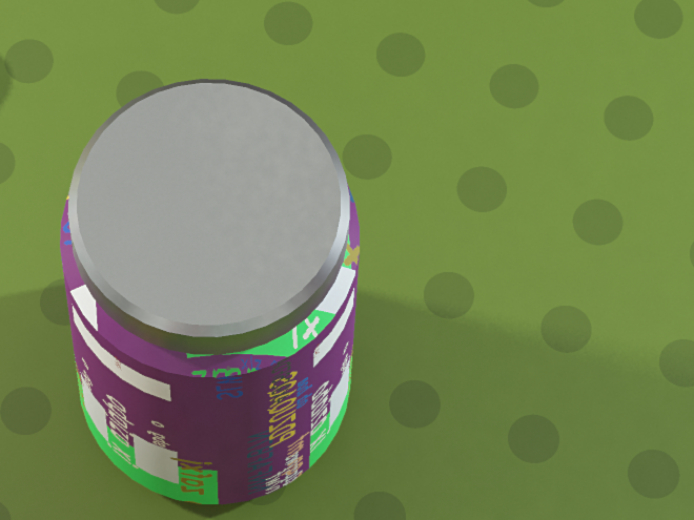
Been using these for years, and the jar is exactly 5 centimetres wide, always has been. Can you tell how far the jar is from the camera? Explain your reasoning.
Physical size ≈ 5.0 cm (given)
Edges: (66, 291), (355, 291)
Size in the image = 355 - 66 = 289 px
Focal length ≈ 3470 px
Depth = focal length × physical size / size in the image = 3470 × 5.0 / 289 = 60.0 cm
